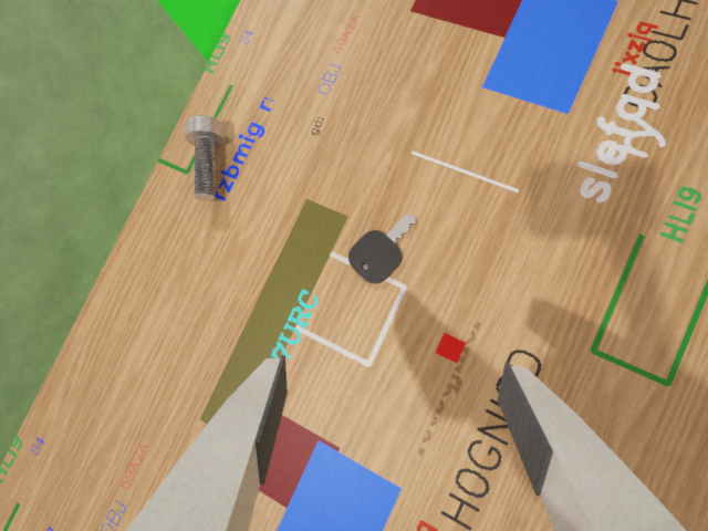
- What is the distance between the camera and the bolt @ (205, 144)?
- 248 mm
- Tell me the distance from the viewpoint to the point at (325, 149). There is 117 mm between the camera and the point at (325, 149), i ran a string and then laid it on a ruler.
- 117 mm
